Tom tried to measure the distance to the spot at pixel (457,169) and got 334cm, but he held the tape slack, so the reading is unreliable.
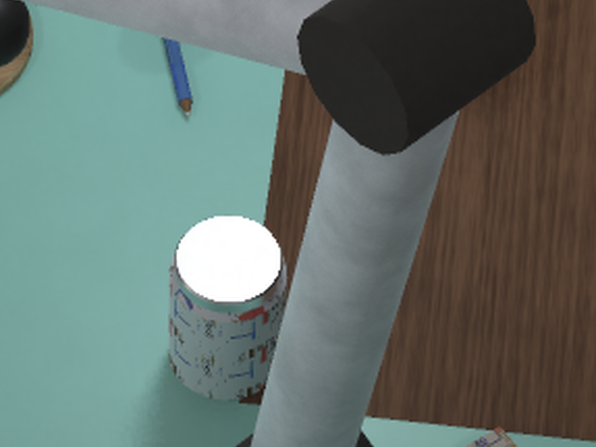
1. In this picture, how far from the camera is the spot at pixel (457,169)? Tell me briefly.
Roughly 306cm.
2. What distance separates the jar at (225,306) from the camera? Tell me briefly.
I'd say 282cm.
